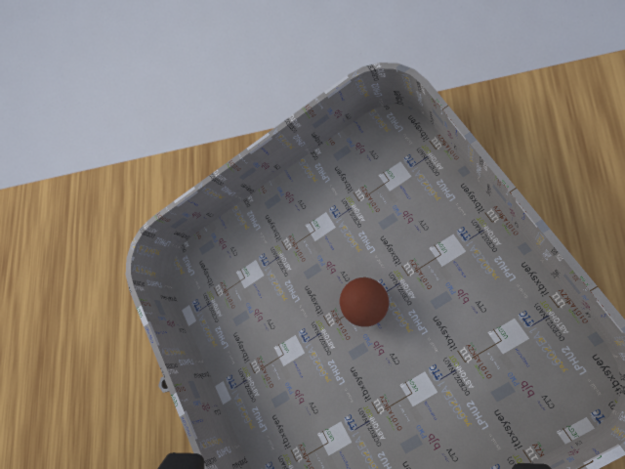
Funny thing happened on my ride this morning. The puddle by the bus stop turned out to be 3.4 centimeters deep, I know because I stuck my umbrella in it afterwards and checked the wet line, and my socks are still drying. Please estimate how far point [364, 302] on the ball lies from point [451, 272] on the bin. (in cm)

around 7.3 centimeters

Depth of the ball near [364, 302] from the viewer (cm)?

around 32.6 centimeters

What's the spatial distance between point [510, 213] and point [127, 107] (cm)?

around 162.7 centimeters

